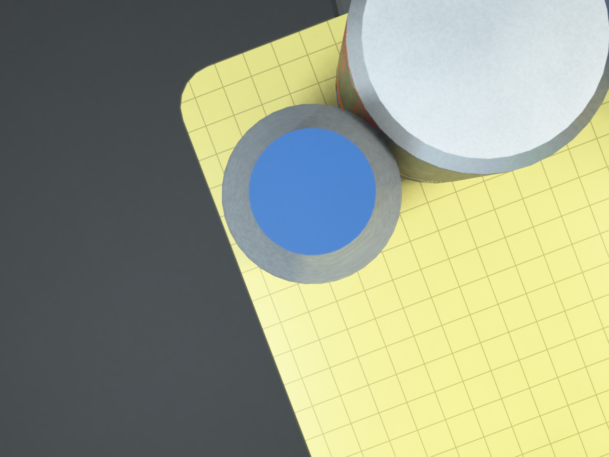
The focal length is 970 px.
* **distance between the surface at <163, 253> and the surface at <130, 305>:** 7.7 centimeters
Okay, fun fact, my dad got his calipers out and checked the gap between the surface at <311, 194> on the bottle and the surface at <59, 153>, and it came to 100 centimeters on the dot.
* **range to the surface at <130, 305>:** 117.9 centimeters
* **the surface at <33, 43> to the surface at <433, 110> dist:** 100.6 centimeters
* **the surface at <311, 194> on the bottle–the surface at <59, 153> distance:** 100 centimeters
